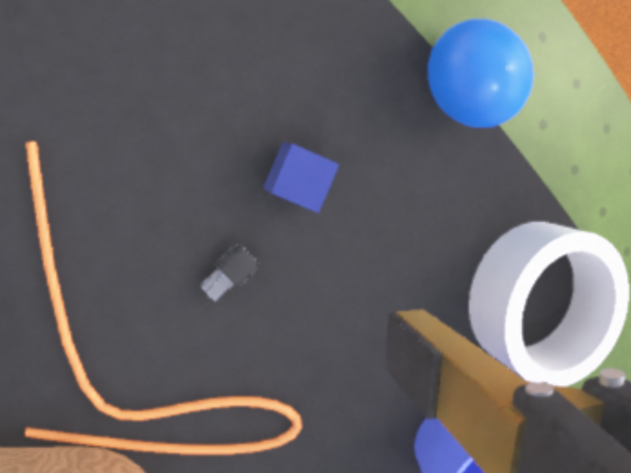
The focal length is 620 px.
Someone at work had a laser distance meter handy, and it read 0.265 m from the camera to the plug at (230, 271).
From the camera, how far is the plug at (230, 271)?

0.265 m

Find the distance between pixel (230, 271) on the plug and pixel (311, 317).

0.049 m

